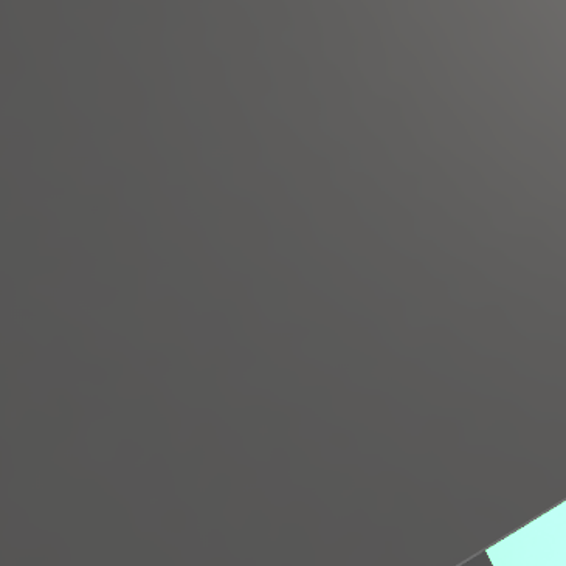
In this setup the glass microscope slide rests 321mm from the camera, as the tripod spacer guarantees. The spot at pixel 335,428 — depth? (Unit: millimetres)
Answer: Somewhere near 10mm.
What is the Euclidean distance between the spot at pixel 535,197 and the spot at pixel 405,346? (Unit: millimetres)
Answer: I get 3mm.
